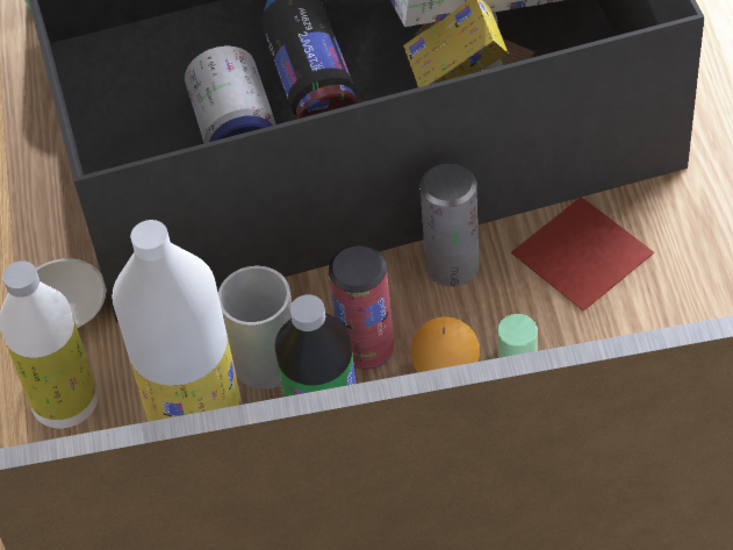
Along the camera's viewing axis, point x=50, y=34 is 2.07 meters out.
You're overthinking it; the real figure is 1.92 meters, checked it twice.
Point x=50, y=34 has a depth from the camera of 1.92 meters.
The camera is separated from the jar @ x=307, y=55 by 1.77 meters.
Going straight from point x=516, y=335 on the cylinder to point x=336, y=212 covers 0.2 meters.
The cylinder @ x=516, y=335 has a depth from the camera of 1.63 meters.
